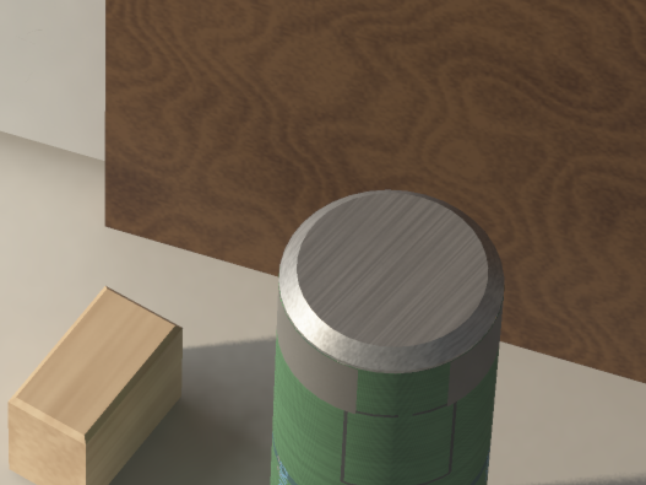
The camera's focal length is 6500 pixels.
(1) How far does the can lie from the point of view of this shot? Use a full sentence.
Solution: Seen from the camera, the can lies at a depth of 1.54m.
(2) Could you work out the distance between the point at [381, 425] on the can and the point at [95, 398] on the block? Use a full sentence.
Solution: As the crow flies, the point at [381, 425] on the can to the point at [95, 398] on the block is 0.12m.
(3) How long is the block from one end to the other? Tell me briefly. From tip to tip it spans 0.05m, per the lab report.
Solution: Along its longest axis, the block measures 0.05m.
